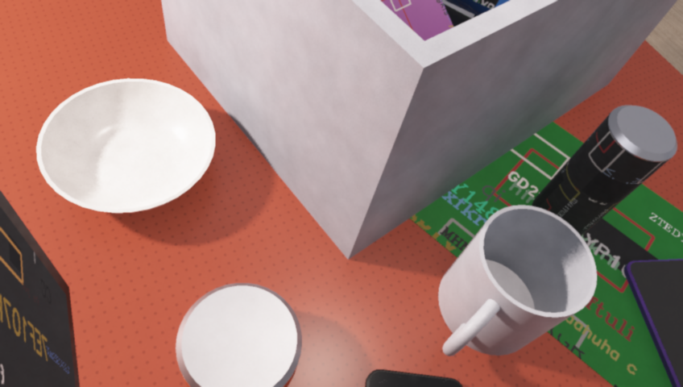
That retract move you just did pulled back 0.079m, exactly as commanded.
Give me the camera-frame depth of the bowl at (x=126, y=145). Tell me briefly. Roughly 0.462m from the viewpoint.
